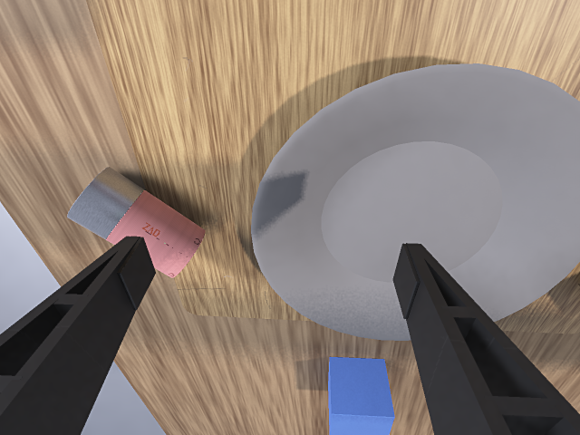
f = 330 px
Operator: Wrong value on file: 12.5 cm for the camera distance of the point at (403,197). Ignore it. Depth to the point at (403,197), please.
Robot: 17.3 cm or so.
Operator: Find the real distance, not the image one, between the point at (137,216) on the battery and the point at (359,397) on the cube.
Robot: That's roughly 20.5 cm.
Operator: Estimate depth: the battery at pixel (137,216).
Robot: 16.4 cm.
